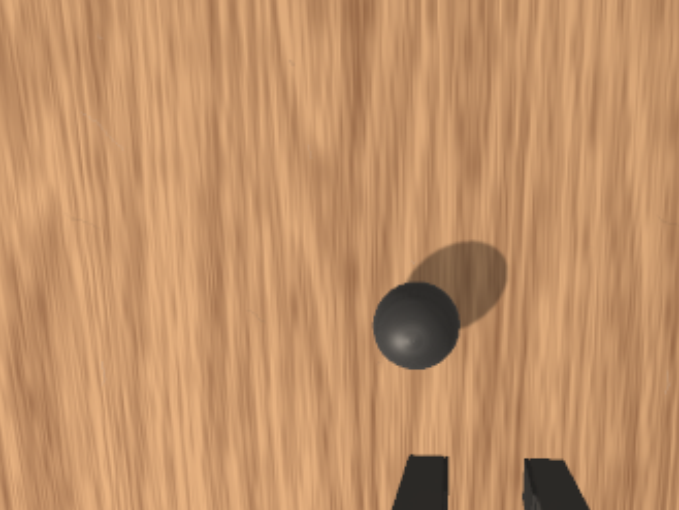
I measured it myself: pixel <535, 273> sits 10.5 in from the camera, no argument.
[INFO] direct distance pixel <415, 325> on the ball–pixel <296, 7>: 6 in
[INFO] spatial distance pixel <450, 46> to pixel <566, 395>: 7 in
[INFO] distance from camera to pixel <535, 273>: 10.5 in
